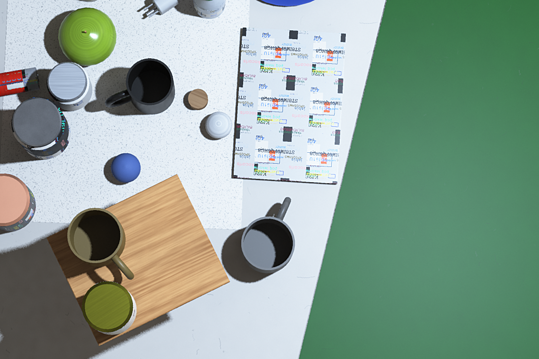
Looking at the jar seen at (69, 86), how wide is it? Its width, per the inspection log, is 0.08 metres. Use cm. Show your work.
Actual size ≈ 8.0 cm (given)
So the width is 8.0 cm.
